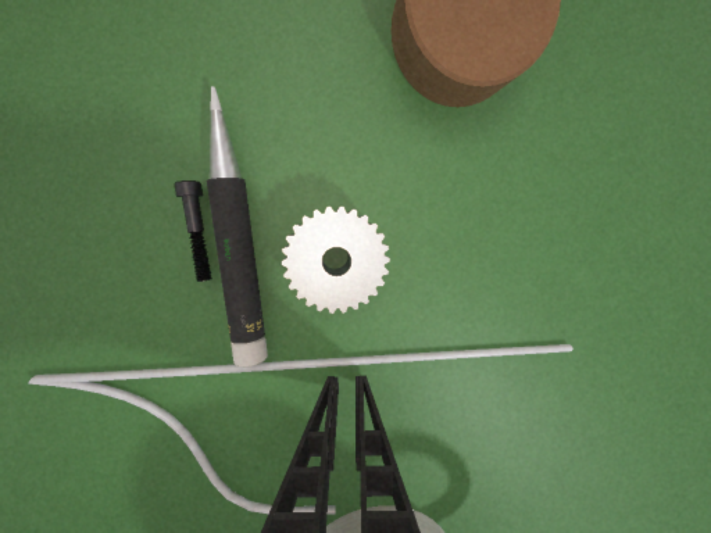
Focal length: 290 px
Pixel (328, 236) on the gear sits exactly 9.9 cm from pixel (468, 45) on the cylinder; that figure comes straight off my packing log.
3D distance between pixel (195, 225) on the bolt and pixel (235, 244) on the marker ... 2.3 cm.
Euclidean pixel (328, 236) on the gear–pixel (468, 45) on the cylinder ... 9.9 cm.
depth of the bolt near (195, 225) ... 13.9 cm.
